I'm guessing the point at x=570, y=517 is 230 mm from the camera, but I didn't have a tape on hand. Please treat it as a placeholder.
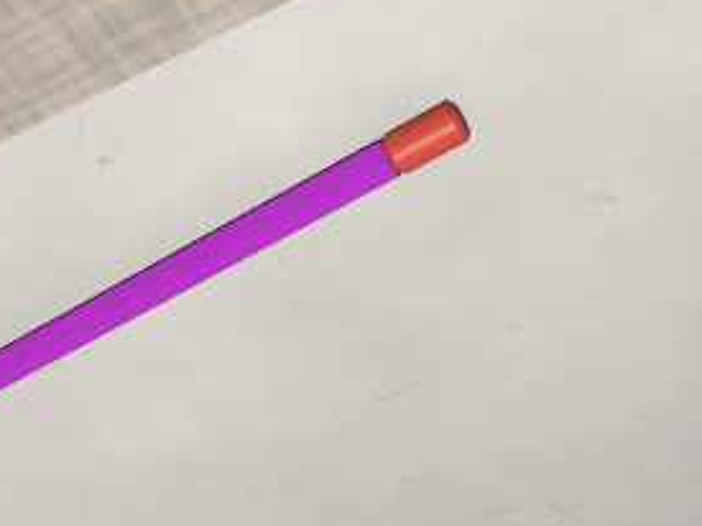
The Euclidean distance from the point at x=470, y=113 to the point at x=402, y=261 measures 38 mm.
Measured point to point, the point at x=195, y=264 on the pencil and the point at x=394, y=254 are 41 mm apart.
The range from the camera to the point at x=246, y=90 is 198 mm.
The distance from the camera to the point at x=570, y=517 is 310 mm.
